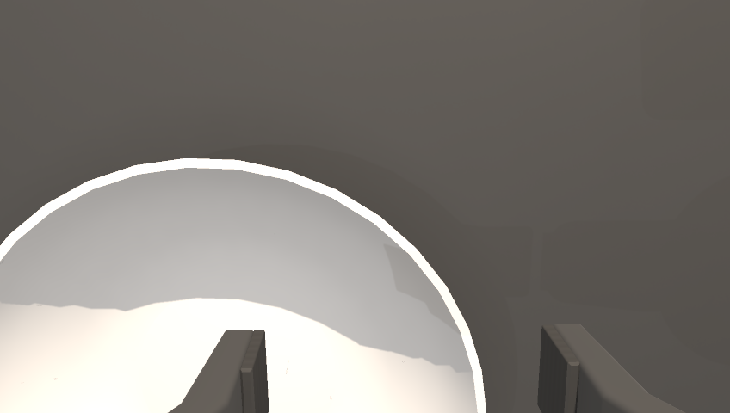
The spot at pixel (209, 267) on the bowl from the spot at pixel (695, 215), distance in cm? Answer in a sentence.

It comes to 18.7 cm.

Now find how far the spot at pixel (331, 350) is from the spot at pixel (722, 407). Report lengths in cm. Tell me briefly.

About 16.1 cm, straight-line.

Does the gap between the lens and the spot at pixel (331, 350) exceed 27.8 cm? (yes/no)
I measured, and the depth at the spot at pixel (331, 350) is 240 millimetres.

no

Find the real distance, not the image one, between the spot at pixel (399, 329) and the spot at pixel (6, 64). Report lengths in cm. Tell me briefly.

Straight line: 16.6 cm.

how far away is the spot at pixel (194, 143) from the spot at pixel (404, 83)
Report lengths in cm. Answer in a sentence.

It comes to 7.7 cm.

